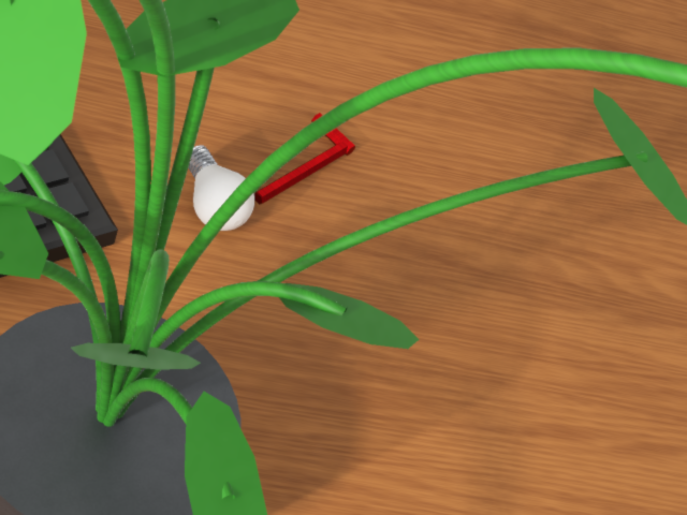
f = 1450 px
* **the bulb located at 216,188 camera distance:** 61.2 cm
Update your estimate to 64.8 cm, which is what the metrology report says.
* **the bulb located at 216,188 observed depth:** 64.8 cm
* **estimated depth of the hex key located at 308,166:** 70 cm
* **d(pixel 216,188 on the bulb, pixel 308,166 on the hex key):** 6.7 cm
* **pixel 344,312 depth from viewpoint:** 40.6 cm
